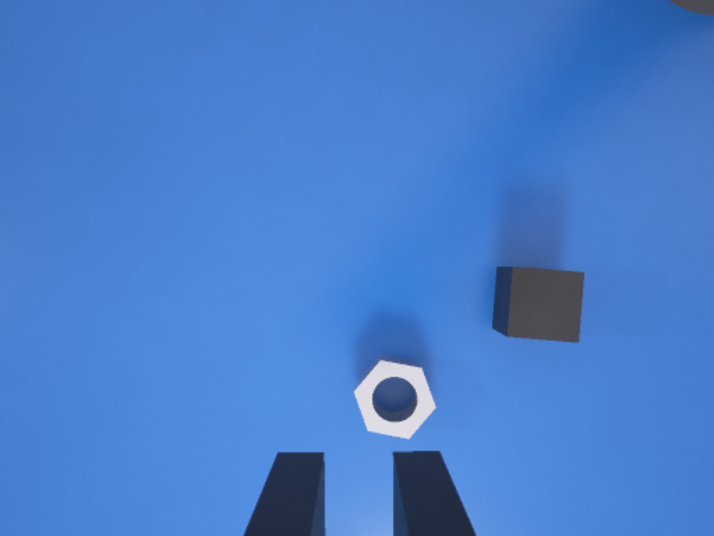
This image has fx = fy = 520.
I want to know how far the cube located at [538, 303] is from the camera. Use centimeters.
25.7

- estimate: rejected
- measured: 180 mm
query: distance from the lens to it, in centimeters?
18

